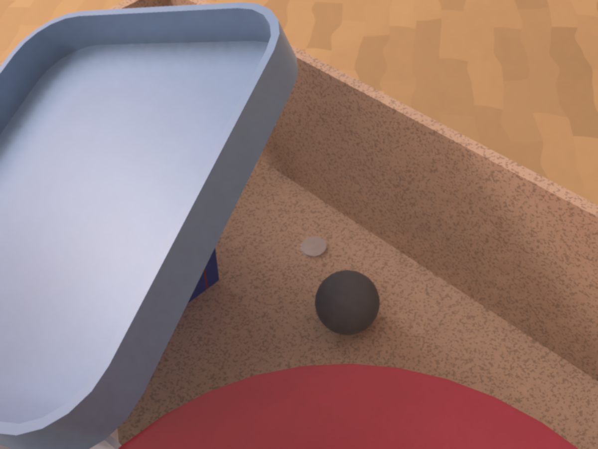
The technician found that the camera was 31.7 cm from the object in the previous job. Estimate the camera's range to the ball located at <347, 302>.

45.8 cm

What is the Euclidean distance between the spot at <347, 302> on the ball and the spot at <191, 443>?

15.6 cm

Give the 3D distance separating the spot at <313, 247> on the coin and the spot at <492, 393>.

15.7 cm

